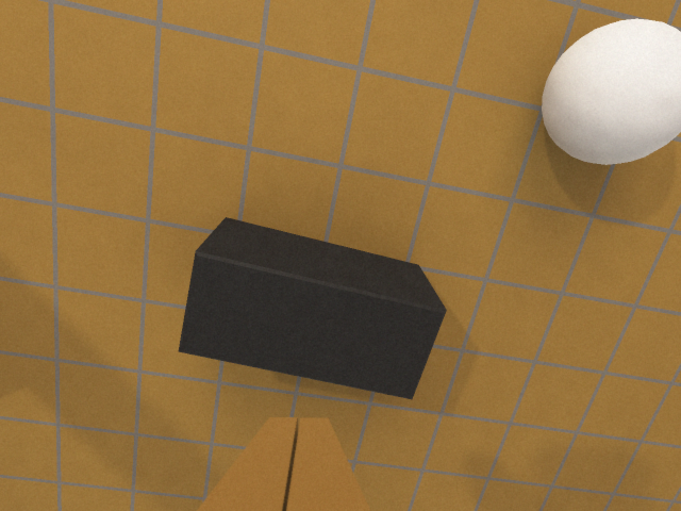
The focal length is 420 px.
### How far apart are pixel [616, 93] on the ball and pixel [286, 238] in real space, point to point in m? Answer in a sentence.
My estimate is 0.175m.

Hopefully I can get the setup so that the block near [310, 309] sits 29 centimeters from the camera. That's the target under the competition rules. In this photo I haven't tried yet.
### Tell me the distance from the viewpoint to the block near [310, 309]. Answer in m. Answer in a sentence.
The camera is 0.204m from the block near [310, 309].

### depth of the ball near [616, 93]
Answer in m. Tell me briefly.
Depth: 0.183m.

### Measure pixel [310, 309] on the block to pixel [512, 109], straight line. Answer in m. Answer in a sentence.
It comes to 0.162m.

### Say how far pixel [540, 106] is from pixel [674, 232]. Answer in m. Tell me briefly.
About 0.125m, straight-line.

